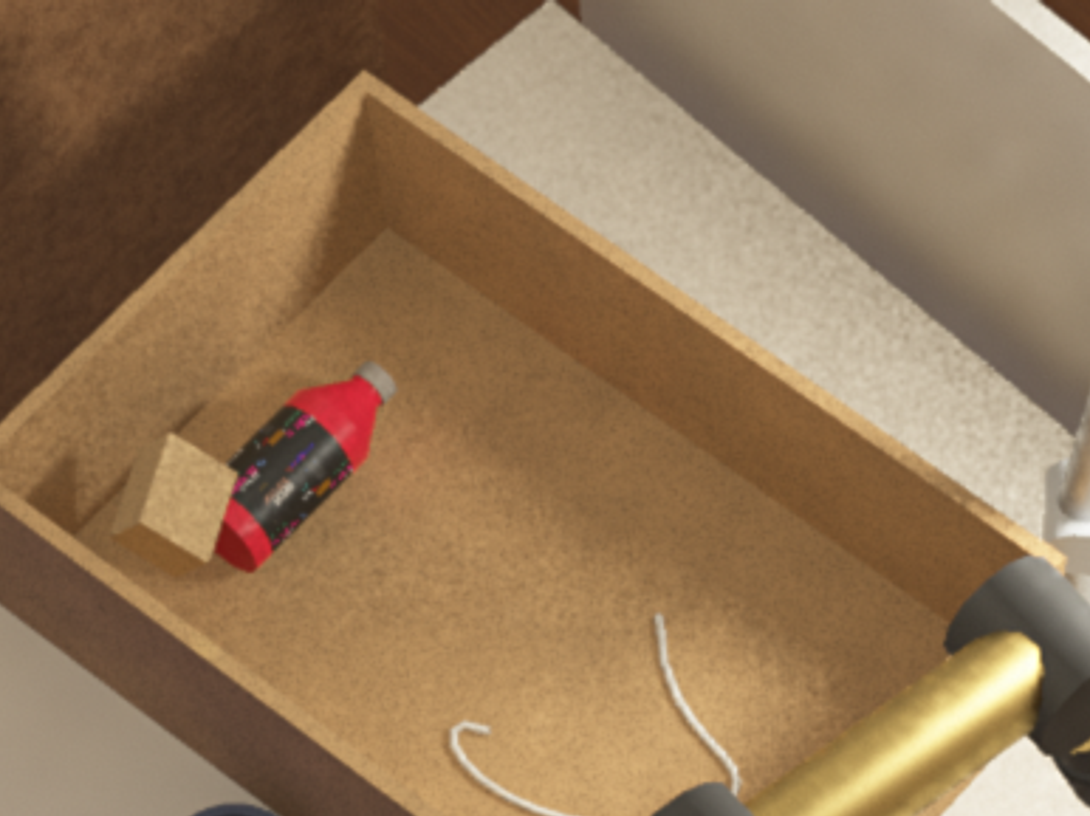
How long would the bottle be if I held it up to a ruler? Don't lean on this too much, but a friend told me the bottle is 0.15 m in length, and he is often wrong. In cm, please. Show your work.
Distance ≈ 385.8 cm
Opposite edges: (216, 540), (382, 374)
Apparent size = sqrt((382 - 216)^2 + (540 - 374)^2) = 235 px
Focal length ≈ 5750 px
Real size = distance * apparent size / focal length = 385.8 * 235 / 5750 = 15.8 cm
